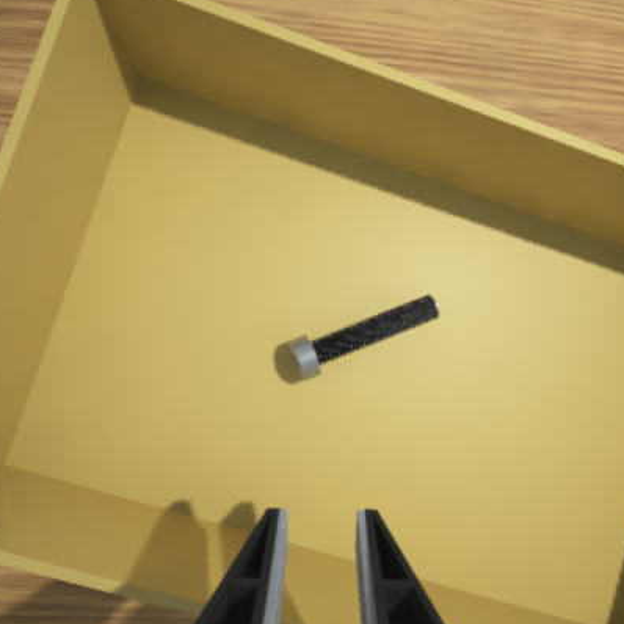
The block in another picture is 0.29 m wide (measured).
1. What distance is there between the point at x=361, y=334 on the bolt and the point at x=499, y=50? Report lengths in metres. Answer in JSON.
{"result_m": 0.156}
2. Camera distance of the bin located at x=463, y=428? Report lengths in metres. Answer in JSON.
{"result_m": 0.204}
